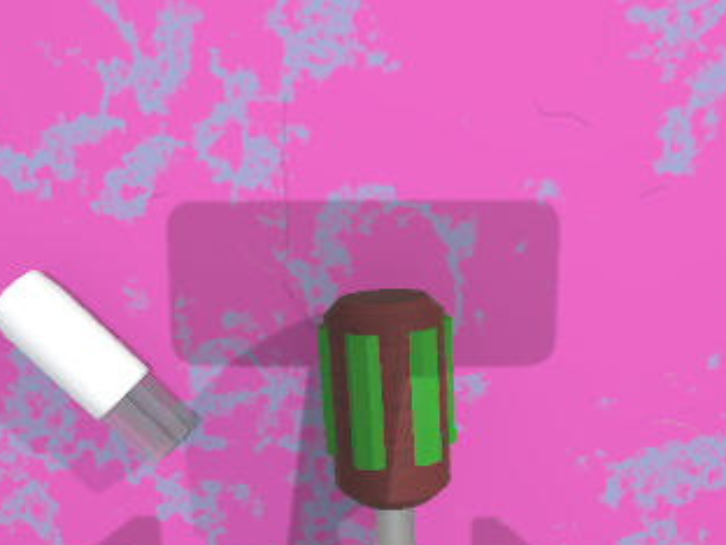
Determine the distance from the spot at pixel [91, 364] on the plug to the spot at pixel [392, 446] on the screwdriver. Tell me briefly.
Looks like 6.3 cm.

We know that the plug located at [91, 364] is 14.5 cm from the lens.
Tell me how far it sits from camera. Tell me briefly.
The answer is 14.5 cm.

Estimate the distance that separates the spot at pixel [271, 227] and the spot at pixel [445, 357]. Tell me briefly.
I get 4.6 cm.

